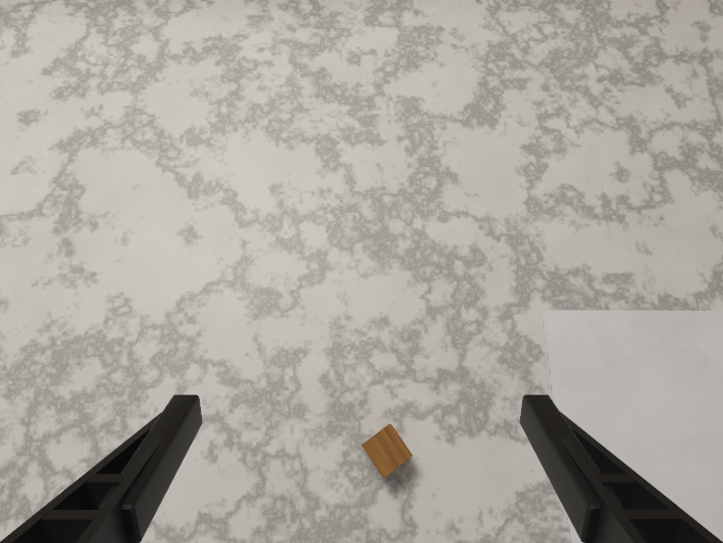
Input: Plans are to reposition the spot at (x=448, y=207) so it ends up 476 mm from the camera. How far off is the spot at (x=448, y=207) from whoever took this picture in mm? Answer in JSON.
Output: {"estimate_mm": 408}
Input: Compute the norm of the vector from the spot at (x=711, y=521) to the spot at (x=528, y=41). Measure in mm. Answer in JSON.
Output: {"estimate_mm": 443}
